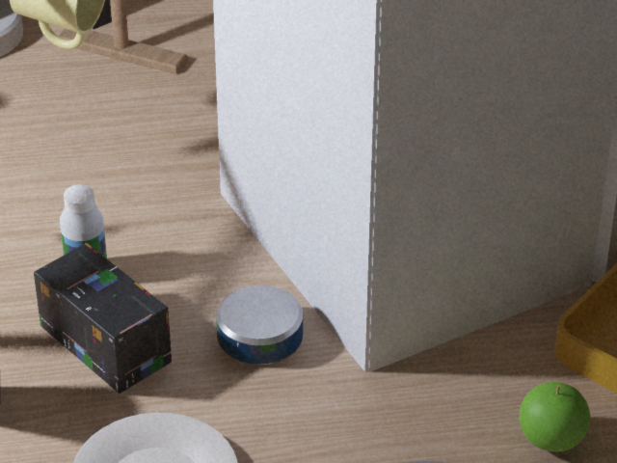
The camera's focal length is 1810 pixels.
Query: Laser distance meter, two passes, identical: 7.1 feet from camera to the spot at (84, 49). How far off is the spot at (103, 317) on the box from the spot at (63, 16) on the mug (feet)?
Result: Approx. 1.1 feet
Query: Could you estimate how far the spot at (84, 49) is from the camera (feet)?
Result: 7.1 feet
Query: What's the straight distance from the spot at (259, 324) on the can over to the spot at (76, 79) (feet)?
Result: Approx. 1.7 feet
